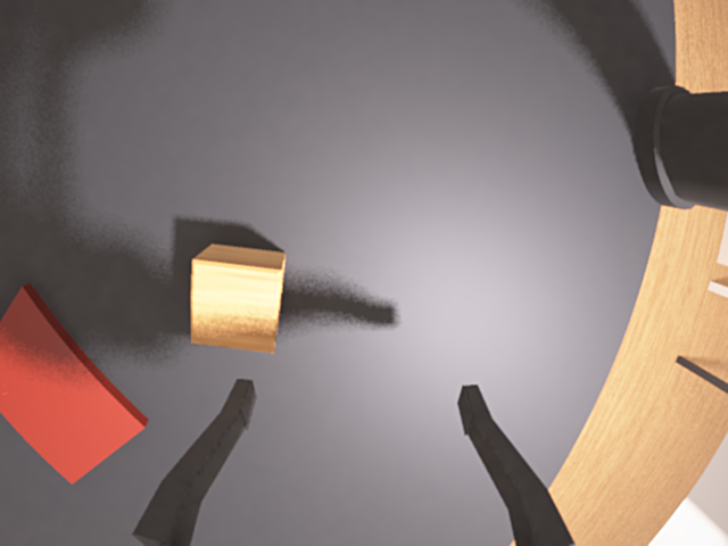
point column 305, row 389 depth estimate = 19.2 centimetres
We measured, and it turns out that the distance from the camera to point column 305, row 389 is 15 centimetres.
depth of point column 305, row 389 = 15 centimetres
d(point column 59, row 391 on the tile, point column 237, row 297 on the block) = 11.7 centimetres
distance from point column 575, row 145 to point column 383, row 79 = 9.2 centimetres
